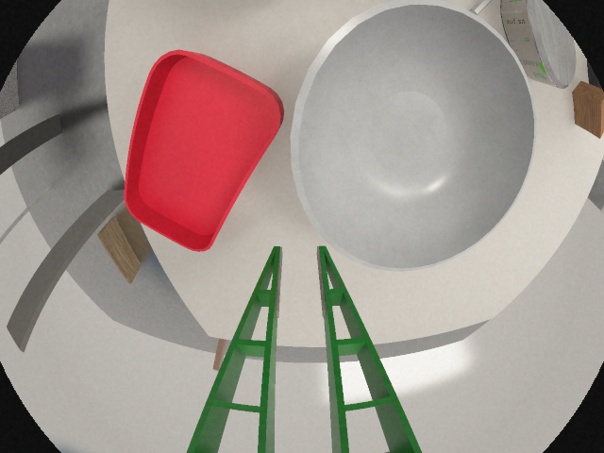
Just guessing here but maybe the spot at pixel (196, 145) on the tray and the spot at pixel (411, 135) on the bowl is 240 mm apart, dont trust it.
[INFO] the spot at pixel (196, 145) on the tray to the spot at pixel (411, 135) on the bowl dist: 136 mm
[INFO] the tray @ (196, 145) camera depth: 113 mm
